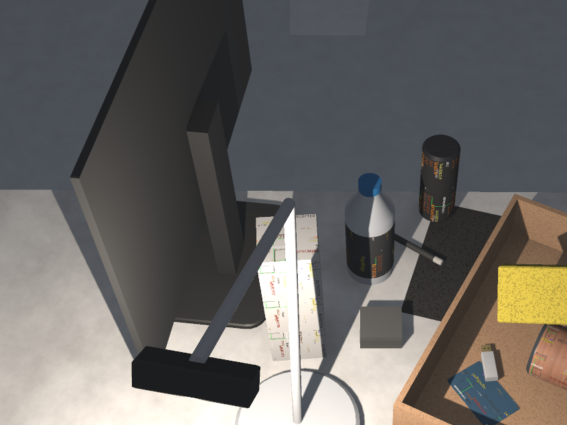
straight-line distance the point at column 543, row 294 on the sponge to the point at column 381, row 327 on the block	21.9 cm.
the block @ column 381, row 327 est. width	5.5 cm.
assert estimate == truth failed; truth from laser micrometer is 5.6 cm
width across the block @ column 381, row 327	5.6 cm.
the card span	8.4 cm.
